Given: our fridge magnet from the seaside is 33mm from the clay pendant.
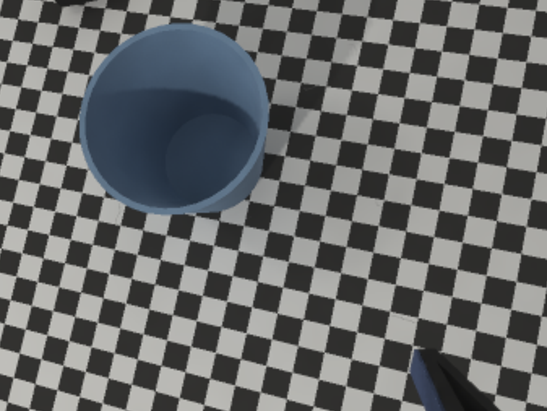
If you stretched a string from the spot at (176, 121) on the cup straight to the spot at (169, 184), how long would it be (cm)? 3.8 cm
